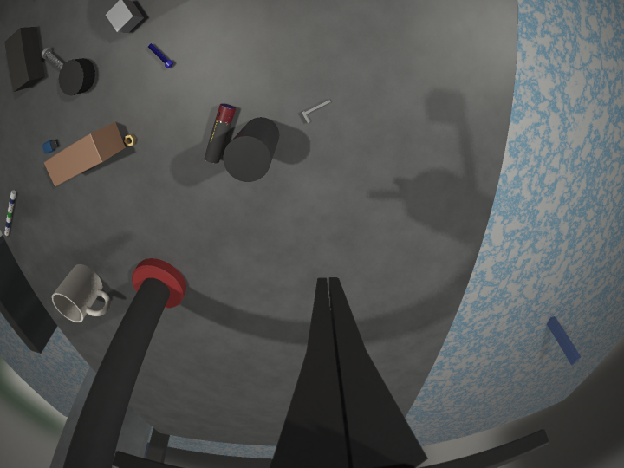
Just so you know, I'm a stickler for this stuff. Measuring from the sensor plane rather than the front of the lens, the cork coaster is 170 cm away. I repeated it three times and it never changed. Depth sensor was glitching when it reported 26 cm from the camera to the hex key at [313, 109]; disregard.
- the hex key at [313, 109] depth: 29.3 cm
